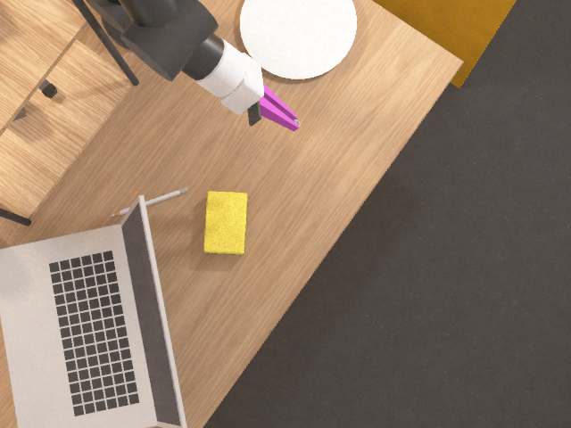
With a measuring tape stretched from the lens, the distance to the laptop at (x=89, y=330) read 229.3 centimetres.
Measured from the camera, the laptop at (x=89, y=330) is 229.3 centimetres away.
